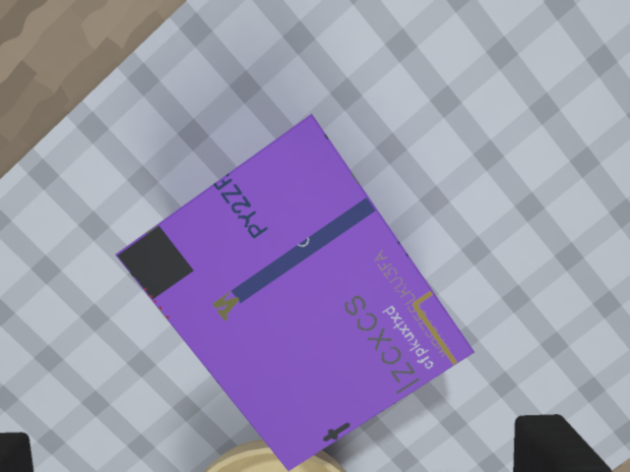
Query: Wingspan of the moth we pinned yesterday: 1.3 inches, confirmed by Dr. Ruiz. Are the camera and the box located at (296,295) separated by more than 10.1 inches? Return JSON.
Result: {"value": false}
